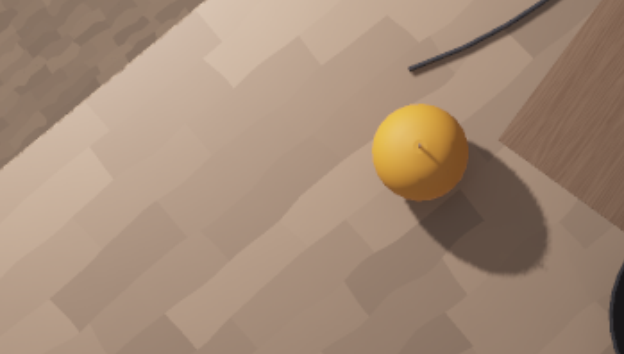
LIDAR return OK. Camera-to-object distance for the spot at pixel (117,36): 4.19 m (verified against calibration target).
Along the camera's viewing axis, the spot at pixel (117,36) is 4.19 m out.
